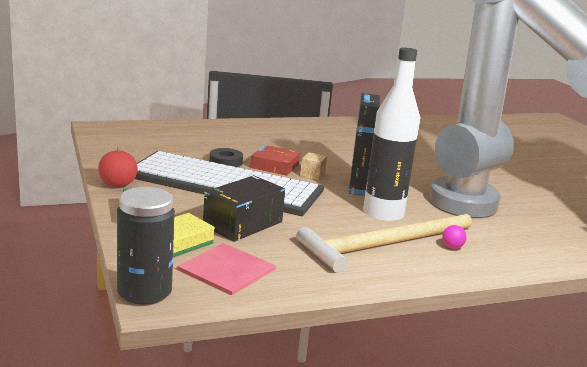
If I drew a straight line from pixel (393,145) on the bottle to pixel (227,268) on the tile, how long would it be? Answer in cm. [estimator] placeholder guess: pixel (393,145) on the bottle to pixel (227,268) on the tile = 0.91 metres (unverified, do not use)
37.4 cm
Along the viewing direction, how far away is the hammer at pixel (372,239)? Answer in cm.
116.5 cm
